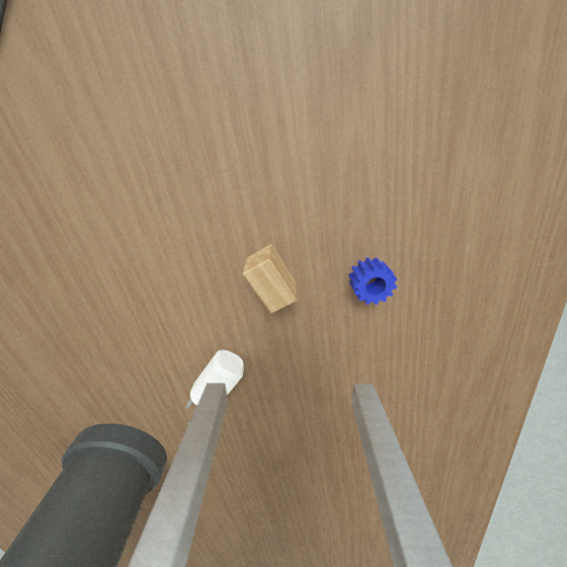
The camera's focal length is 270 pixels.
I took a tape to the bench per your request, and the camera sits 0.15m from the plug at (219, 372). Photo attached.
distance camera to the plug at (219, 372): 0.15m
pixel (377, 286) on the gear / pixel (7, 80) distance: 0.184m
